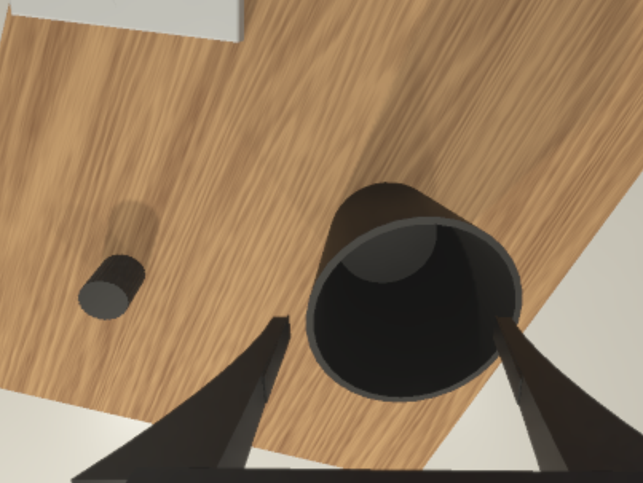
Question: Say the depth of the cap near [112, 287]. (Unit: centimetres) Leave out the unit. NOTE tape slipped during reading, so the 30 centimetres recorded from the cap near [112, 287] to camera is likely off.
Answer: 23

